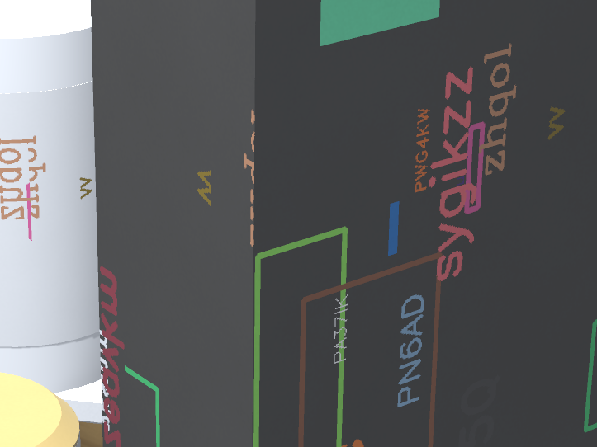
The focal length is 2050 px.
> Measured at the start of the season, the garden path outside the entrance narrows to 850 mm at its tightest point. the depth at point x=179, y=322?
423 mm
